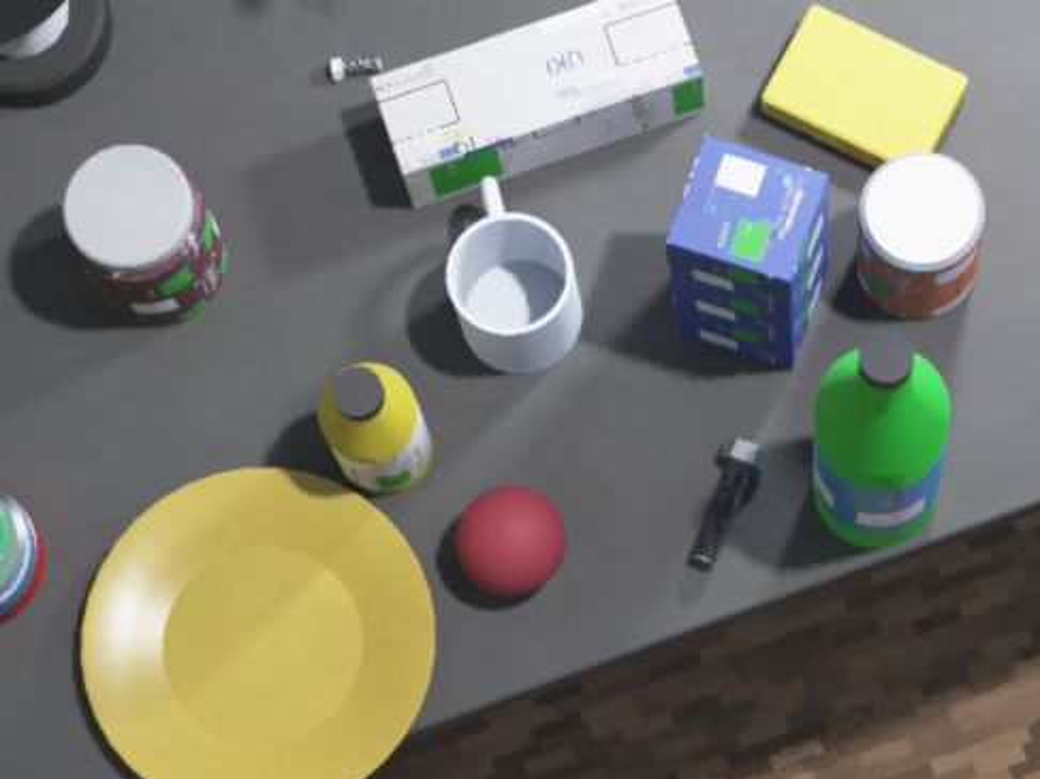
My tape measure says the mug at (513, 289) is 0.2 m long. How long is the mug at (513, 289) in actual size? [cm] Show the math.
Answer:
Physical span = 20.0 cm (your figure)
No estimate is needed, so the answer is 20.0 cm.
